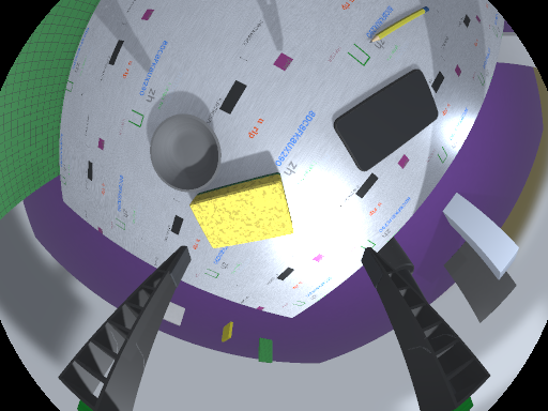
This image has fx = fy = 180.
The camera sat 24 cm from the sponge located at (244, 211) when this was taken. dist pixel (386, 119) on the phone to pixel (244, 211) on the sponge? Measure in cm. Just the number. 23
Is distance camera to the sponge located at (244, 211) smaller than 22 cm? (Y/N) N
